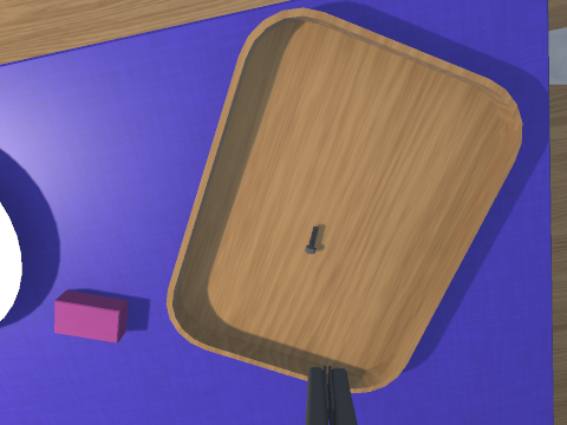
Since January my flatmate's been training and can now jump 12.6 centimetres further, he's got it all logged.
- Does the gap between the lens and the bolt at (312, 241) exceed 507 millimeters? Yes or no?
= no
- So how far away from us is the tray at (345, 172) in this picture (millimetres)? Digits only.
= 322
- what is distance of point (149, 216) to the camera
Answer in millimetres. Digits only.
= 342
